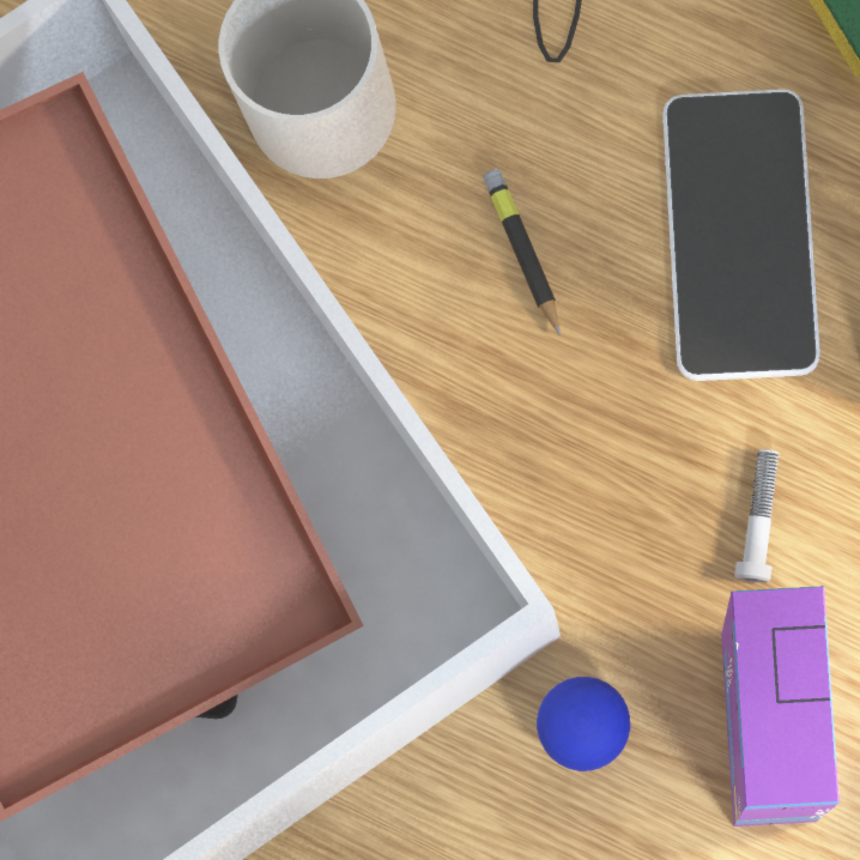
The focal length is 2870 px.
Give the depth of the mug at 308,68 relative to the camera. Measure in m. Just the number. 1.54
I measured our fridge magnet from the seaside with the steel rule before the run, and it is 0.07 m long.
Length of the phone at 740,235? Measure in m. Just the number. 0.15
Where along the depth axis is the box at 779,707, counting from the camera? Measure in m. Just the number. 1.3
